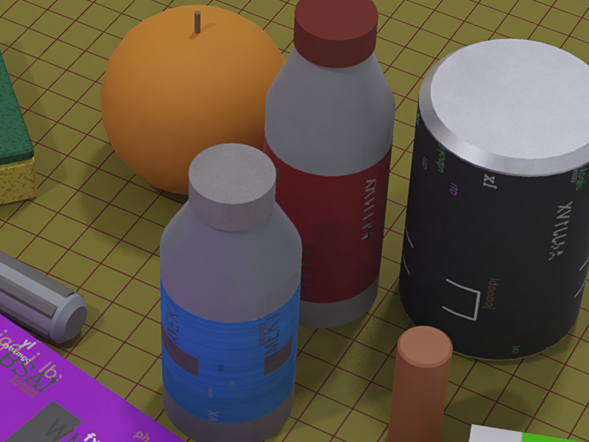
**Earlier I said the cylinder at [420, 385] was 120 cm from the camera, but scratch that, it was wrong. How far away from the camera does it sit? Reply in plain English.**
Close to 71.5 cm.

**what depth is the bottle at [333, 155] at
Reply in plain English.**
Somewhere near 72.3 cm.

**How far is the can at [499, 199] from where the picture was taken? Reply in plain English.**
71.4 cm.

